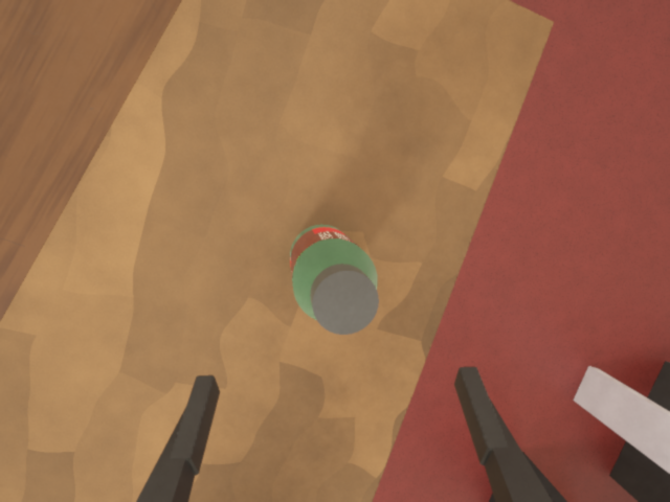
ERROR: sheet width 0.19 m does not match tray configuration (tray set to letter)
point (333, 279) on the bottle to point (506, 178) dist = 1.186 m
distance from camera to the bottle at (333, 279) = 0.155 m
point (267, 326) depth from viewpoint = 0.26 m
